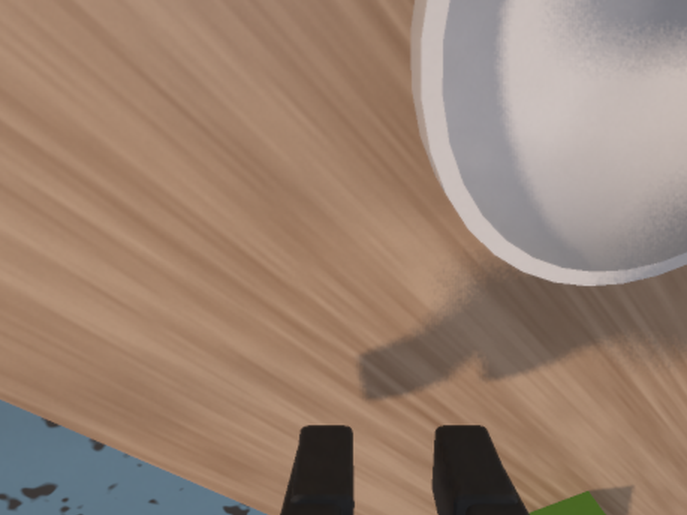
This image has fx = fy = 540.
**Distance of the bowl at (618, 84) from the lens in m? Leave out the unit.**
0.111

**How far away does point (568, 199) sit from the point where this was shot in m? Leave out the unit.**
0.111

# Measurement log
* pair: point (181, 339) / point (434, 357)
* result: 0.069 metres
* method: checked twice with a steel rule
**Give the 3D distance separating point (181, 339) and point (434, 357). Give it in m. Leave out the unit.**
0.069

